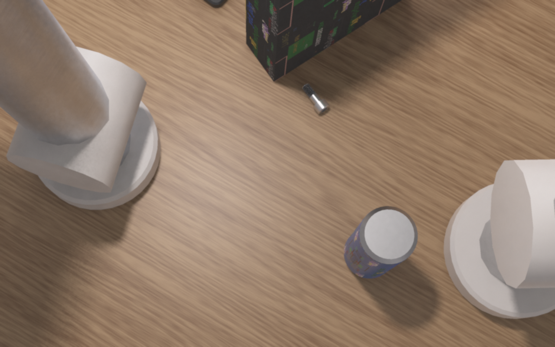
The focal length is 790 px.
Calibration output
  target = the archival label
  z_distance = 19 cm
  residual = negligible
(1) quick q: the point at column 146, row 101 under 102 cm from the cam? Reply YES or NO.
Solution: YES.
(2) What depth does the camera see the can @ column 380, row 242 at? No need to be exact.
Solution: About 71 cm.
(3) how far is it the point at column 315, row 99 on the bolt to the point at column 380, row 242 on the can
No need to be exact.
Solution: About 22 cm.
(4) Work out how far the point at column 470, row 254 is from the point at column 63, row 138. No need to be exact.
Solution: About 42 cm.
